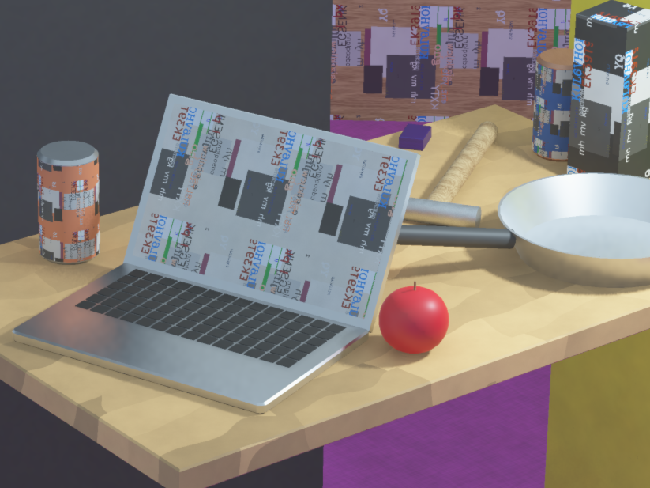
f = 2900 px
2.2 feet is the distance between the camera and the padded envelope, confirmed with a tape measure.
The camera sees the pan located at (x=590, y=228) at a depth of 10.7 feet.
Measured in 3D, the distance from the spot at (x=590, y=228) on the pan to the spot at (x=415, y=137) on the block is 1 foot.
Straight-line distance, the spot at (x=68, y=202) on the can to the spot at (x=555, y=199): 1.8 feet.
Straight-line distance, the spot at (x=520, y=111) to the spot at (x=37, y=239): 9.8 feet.
